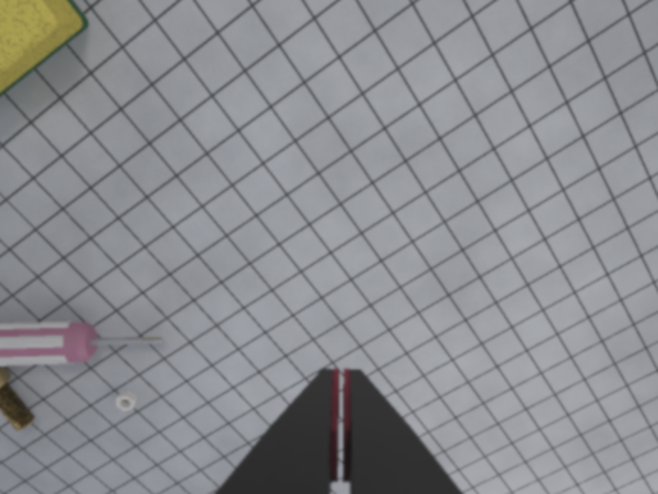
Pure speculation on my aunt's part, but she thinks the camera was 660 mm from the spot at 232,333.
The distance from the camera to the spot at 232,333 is 292 mm.
